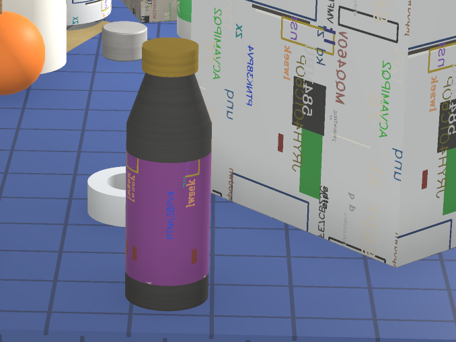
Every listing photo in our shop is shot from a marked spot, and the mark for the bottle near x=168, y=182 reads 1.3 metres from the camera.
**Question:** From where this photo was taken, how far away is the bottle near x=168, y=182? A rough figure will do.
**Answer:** 1.3 metres

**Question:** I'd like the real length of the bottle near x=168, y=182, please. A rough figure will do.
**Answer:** 0.17 metres

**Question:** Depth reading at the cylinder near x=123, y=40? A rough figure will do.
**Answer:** 1.81 metres

